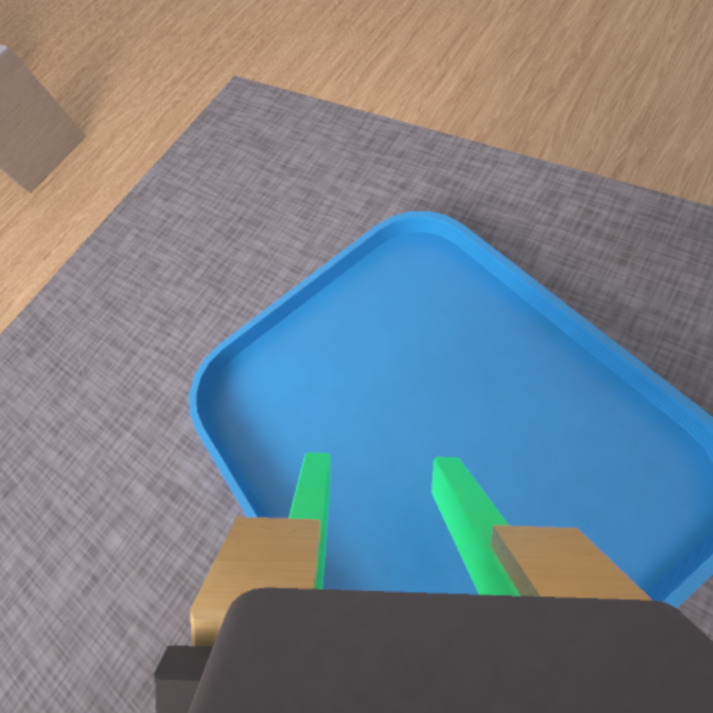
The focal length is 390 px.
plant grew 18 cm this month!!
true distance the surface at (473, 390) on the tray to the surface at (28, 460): 33 cm.
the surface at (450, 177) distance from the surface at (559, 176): 8 cm.
